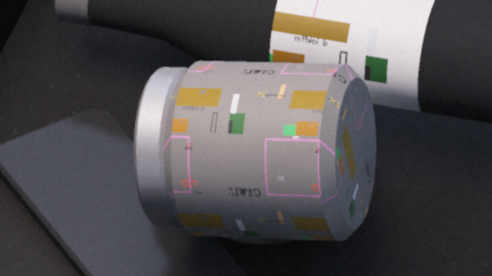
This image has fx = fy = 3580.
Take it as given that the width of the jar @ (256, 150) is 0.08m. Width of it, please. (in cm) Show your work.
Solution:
Physical size ≈ 8.0 cm (your figure)
Answer: 8.0 cm
